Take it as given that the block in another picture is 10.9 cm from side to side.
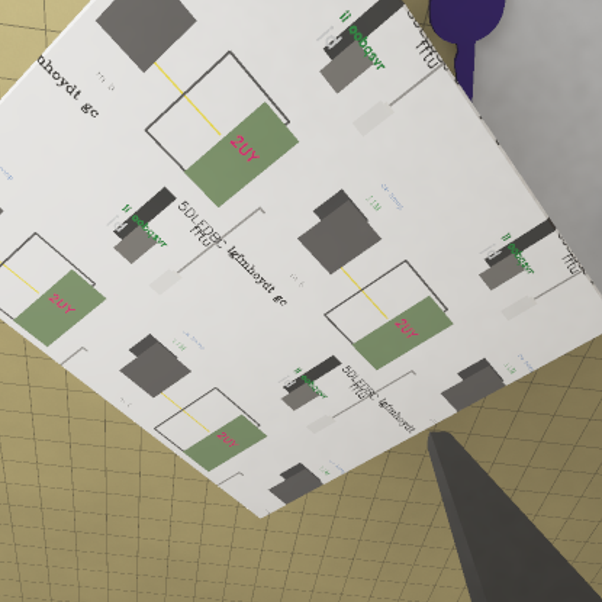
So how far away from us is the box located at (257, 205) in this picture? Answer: 16.6 cm
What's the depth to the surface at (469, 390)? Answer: 20.6 cm
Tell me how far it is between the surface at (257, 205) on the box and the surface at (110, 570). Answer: 34.7 cm
